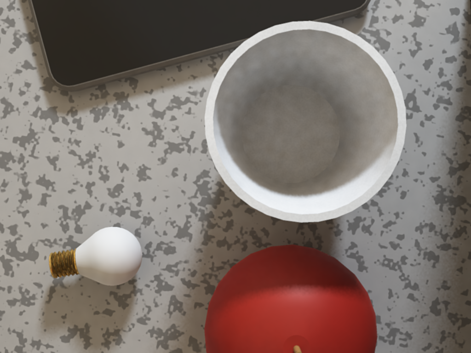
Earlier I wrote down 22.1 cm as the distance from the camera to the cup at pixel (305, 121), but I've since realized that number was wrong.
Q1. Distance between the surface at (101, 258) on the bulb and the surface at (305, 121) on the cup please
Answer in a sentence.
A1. A string stretched from the surface at (101, 258) on the bulb to the surface at (305, 121) on the cup would measure 11 cm.

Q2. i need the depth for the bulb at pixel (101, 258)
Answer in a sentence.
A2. The z-distance from the camera to the bulb at pixel (101, 258) is 31.7 cm.

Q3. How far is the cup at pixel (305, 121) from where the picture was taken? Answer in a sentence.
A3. The cup at pixel (305, 121) is at a depth of 33.9 cm.

